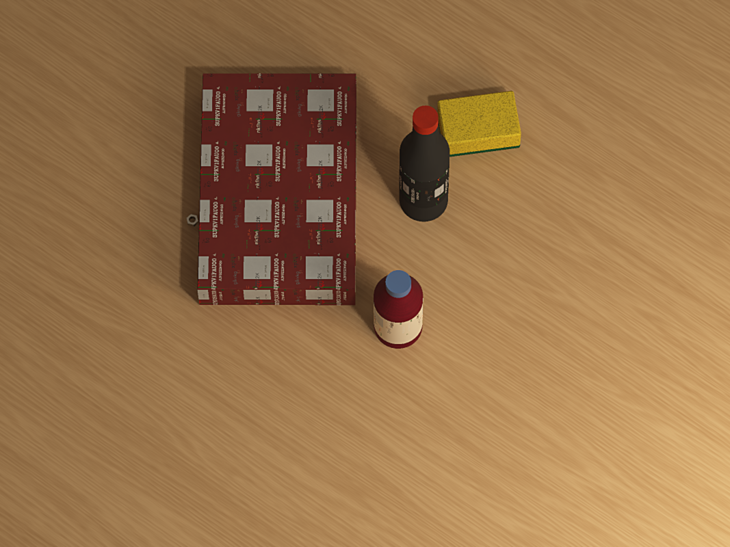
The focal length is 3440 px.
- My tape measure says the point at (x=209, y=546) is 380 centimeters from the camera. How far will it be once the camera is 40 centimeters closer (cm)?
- 340 centimeters
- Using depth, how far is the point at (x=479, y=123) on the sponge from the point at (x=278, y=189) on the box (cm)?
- 25 centimeters
